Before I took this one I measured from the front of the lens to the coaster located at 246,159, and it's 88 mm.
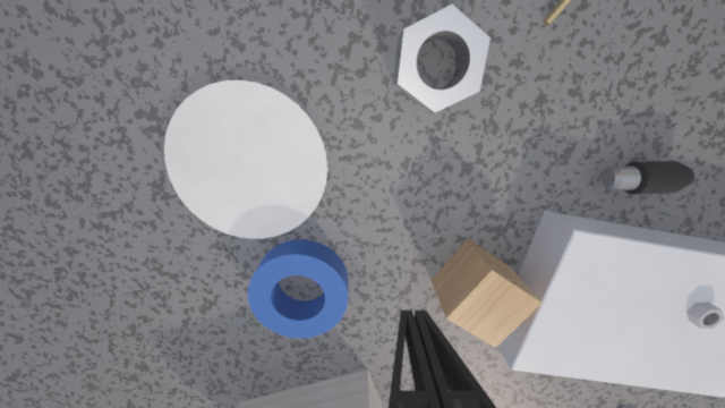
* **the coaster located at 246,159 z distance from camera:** 88 mm
